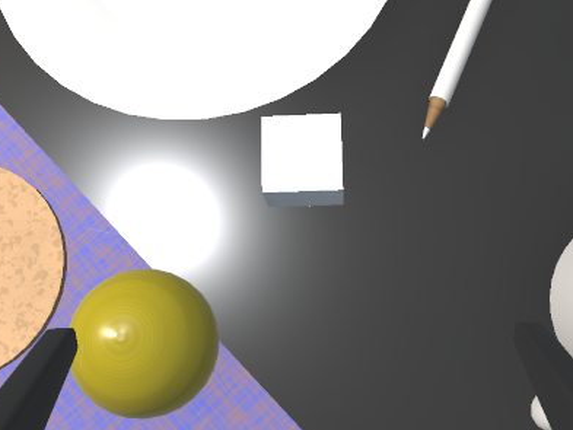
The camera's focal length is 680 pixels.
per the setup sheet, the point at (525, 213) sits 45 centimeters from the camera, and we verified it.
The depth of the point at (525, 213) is 45 centimeters.
